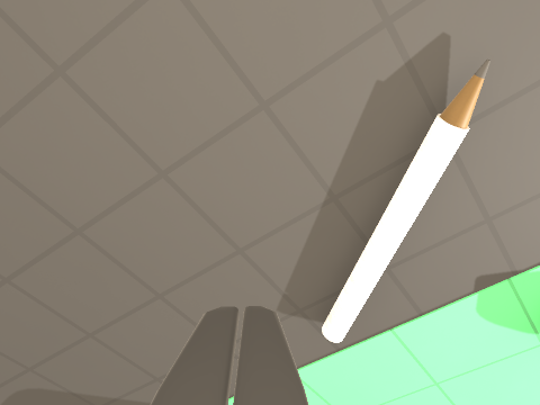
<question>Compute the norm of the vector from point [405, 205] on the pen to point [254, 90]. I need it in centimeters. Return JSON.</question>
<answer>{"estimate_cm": 6.3}</answer>
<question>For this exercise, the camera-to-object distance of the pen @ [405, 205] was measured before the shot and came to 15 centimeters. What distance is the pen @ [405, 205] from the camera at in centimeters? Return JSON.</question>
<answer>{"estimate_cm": 15}</answer>
